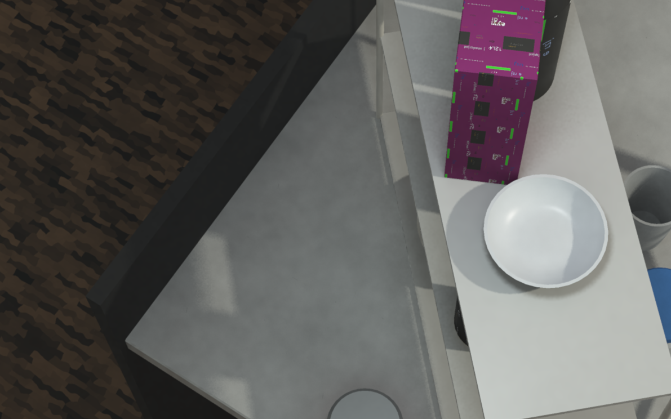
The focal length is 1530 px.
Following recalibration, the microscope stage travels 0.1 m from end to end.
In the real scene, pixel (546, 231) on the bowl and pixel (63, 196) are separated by 1.4 m, point to point.
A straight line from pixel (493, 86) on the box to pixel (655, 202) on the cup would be 0.6 m long.
